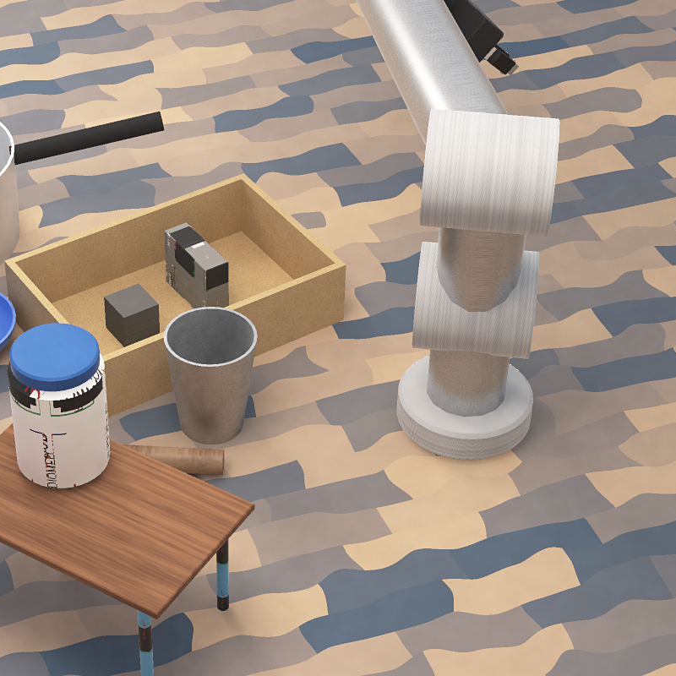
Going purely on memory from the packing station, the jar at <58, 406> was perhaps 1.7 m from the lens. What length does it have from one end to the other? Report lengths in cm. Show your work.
Depth ≈ 154.7 cm
Edges: (53, 324), (63, 487)
Size in the image = √((63 - 53)² + (487 - 324)²) = 163 px
Focal length ≈ 1810 px
Actual size = depth × size in the image / focal length = 154.7 × 163 / 1810 = 13.9 cm
